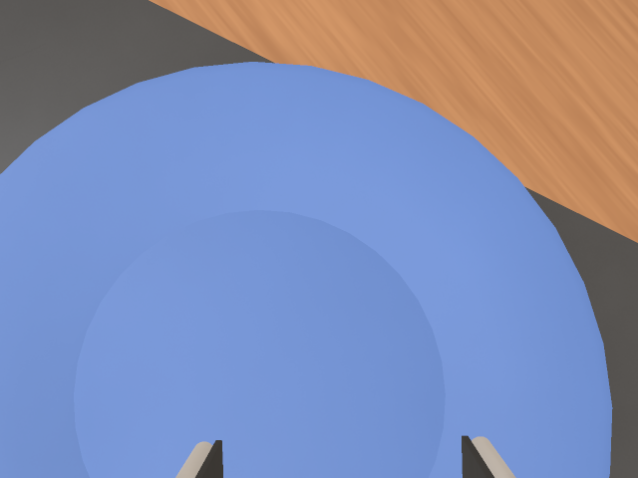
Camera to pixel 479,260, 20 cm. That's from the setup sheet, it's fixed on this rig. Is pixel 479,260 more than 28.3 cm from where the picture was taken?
no

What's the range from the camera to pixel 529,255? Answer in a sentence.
The depth is 19.3 cm.

